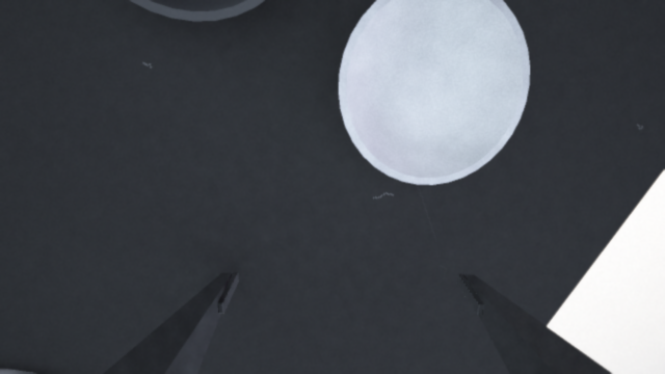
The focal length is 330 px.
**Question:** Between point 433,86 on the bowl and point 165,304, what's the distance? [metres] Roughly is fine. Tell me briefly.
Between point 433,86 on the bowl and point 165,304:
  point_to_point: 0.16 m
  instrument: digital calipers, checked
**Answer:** It's 0.16 m.

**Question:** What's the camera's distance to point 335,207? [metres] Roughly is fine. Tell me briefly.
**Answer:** It's 0.16 m away.

